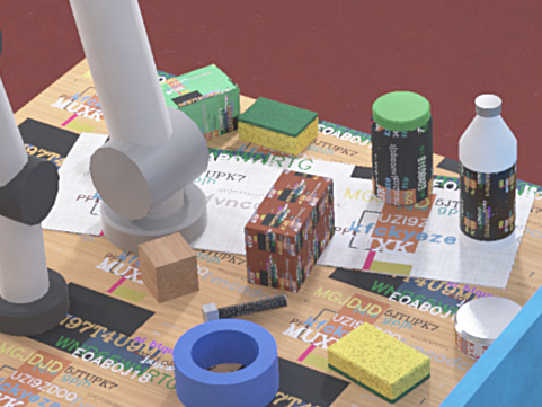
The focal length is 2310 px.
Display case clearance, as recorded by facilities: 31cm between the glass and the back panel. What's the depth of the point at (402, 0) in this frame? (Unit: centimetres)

484cm

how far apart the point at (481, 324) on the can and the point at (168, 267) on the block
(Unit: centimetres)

37cm

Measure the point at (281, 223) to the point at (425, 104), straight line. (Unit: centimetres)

25cm

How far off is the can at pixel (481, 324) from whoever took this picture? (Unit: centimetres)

259cm

